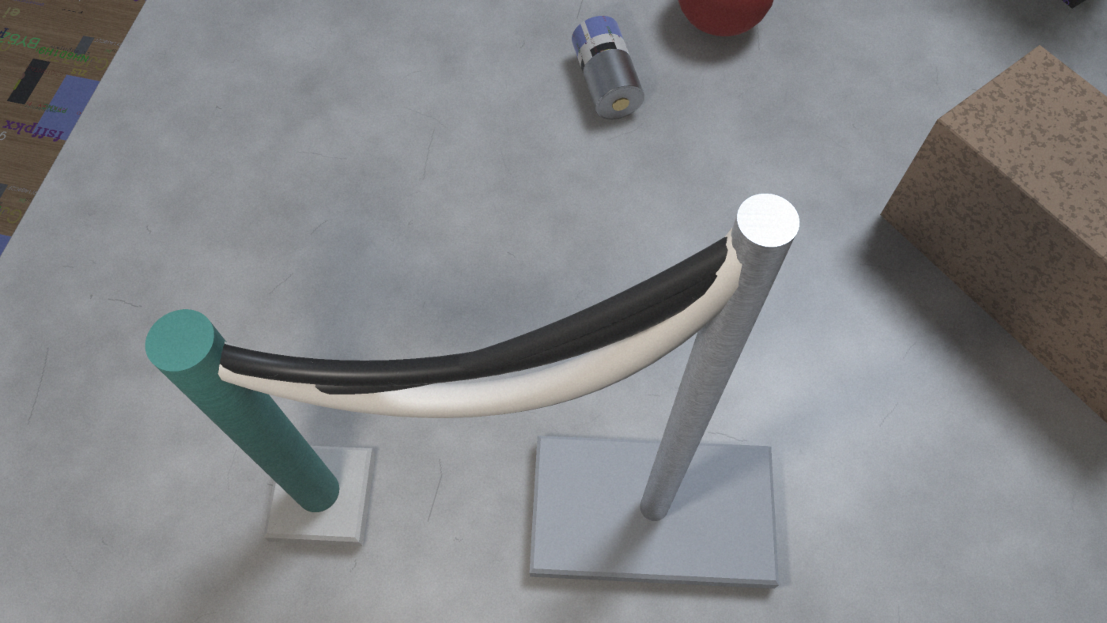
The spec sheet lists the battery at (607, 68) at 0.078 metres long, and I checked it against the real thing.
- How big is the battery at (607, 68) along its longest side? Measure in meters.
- You said it's 0.078 metres.
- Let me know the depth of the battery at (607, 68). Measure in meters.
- 0.67 metres from the camera.
